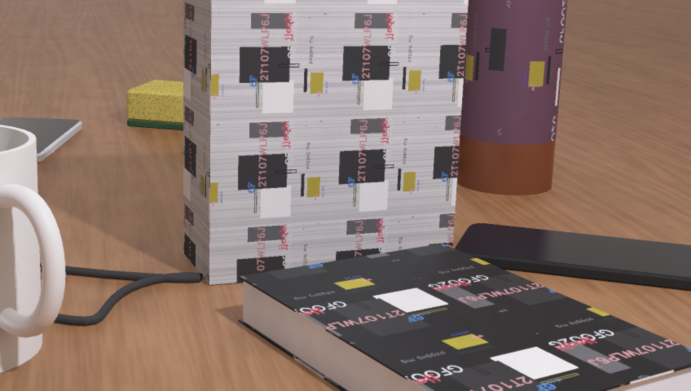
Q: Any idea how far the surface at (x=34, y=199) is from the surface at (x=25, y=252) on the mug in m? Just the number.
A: 0.044
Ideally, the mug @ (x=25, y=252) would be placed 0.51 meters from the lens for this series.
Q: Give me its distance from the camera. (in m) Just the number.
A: 0.521
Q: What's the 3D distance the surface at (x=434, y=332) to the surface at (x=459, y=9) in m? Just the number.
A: 0.222
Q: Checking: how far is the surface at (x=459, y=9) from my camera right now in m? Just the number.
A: 0.659
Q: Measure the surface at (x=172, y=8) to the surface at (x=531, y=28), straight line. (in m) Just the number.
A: 1.495
